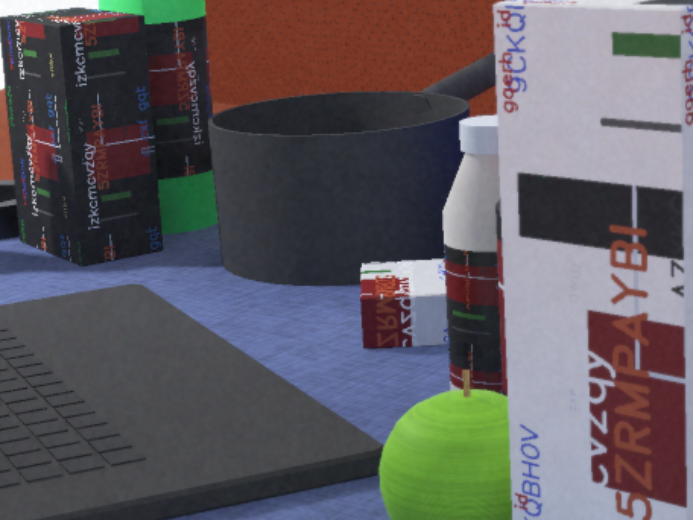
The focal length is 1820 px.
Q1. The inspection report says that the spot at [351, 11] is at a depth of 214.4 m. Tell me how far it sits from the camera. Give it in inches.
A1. Roughly 214.4 inches. The 214.4 m figure must have the wrong number or unit.

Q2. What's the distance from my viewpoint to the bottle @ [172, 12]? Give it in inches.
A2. around 49.7 inches

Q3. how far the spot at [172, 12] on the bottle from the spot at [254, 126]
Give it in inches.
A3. around 4 inches

